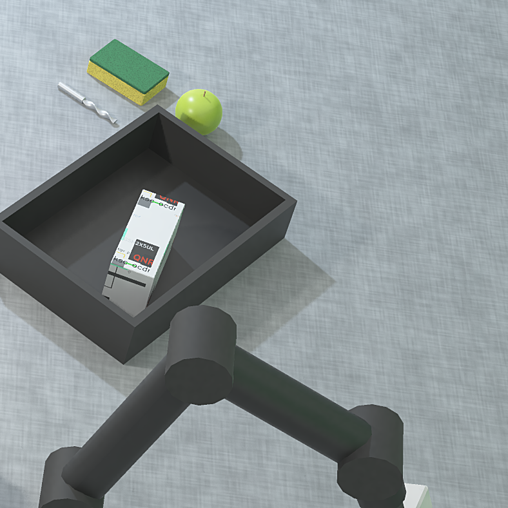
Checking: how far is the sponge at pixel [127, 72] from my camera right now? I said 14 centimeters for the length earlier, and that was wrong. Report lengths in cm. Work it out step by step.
Actual size ≈ 11.2 cm
Edges: (96, 53), (158, 91)
Apparent size = sqrt((158 - 96)^2 + (91 - 53)^2) = 73 px
Focal length ≈ 2440 px
Depth = focal length * actual size / apparent size = 2440 * 11.2 / 73 = 374.4 cm
